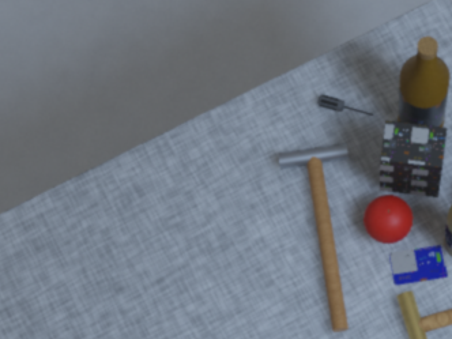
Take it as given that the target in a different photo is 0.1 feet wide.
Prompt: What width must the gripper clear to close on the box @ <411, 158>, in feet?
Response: Approx. 0.3 feet

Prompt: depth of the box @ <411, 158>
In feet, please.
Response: Approx. 7.8 feet

